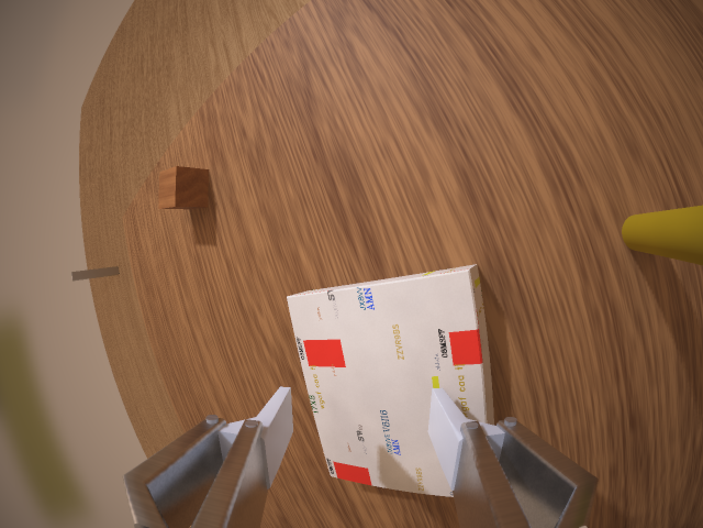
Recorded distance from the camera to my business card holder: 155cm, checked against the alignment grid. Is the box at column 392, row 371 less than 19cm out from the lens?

yep

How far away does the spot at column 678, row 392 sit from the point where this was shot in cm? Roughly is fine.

10cm

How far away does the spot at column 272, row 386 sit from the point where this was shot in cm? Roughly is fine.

24cm

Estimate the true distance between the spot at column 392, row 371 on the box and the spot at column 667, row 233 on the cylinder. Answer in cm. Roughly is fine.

14cm

